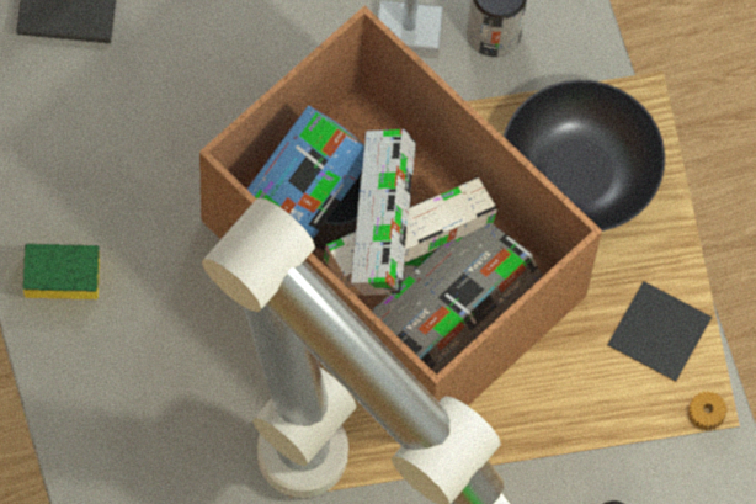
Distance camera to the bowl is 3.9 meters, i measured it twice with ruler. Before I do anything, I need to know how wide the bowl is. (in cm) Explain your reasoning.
Distance from the camera ~ 390.0 cm (your figure)
Endpoints: (540, 90), (653, 198)
Size in pixels = sqrt((653 - 540)**2 + (198 - 90)**2) = 156 px
Focal length ~ 4050 px
Real size = distance from the camera * size in pixels / focal length = 390.0 * 156 / 4050 = 15.0 cm
